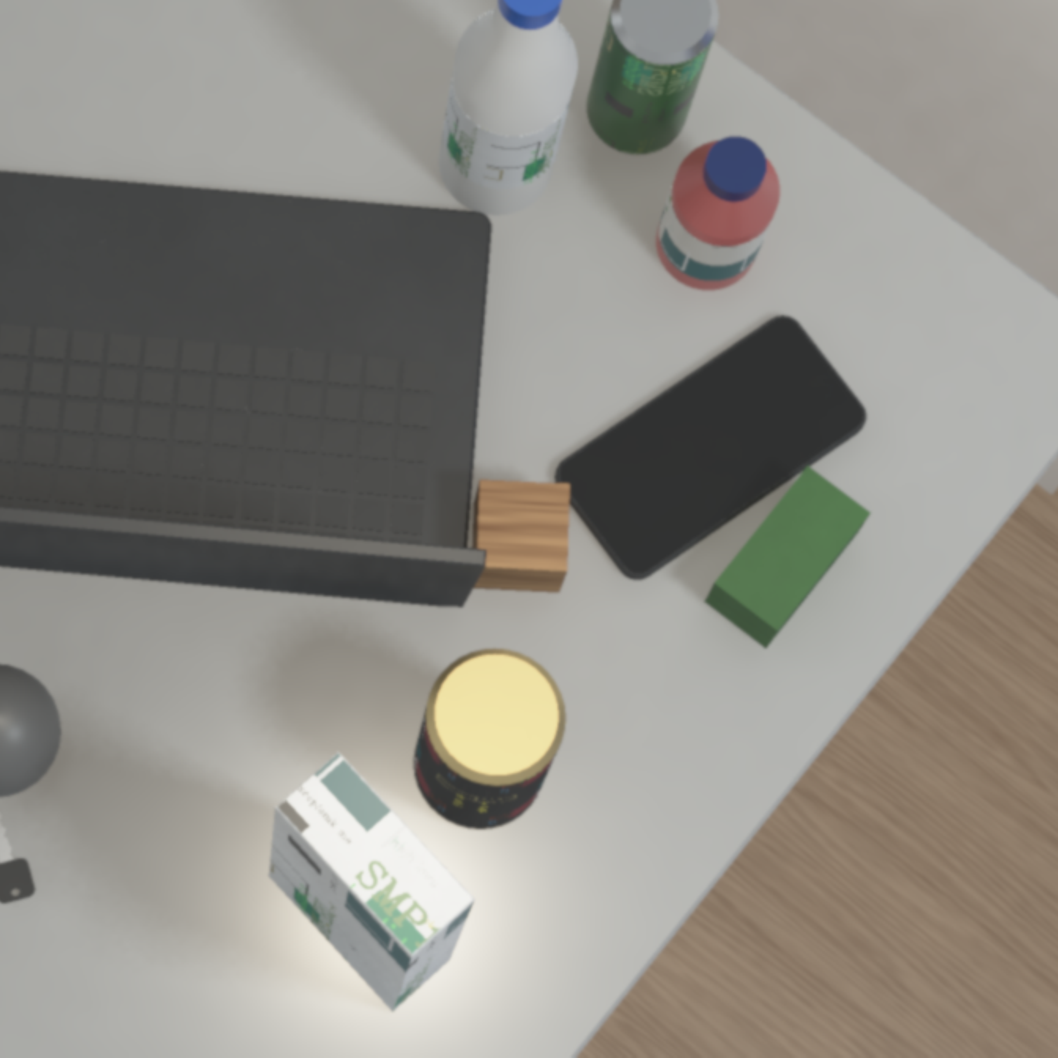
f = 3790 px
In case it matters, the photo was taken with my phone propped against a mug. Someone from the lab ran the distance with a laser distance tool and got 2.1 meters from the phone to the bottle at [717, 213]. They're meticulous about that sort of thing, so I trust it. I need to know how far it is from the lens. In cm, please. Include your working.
Distance ≈ 210.0 cm (given)
There's nothing to calculate: the depth is 210.0 cm.
